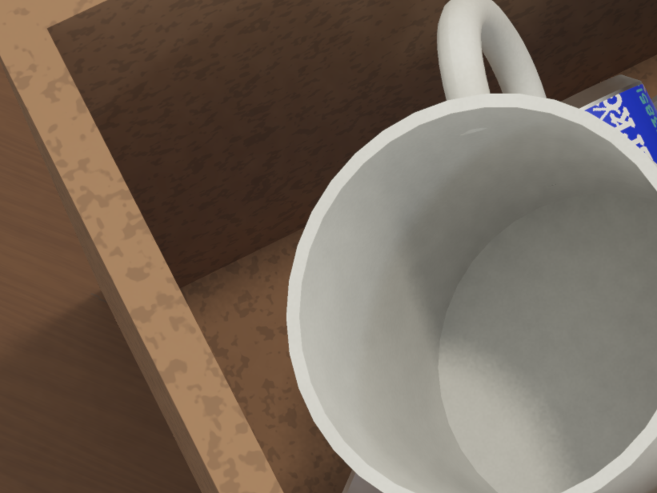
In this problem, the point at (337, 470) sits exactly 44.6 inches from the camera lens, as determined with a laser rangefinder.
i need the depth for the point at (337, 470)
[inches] 44.6
